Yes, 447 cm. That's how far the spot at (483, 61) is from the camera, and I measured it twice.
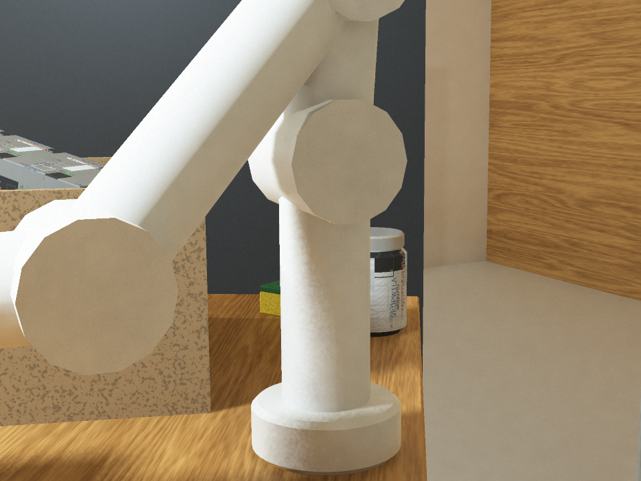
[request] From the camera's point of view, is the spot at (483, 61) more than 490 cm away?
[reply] No.
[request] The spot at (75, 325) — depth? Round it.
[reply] Around 40 cm.
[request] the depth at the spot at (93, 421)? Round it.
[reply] Around 62 cm.
